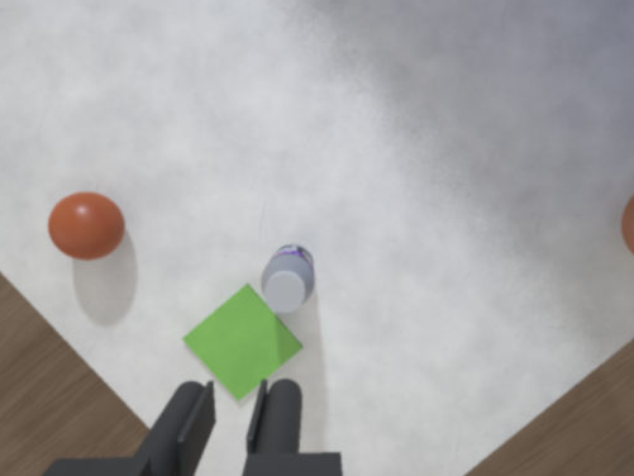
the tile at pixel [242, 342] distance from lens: 47 centimetres
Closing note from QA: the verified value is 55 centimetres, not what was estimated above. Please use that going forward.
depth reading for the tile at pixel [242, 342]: 55 centimetres
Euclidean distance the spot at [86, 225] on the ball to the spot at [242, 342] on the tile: 22 centimetres
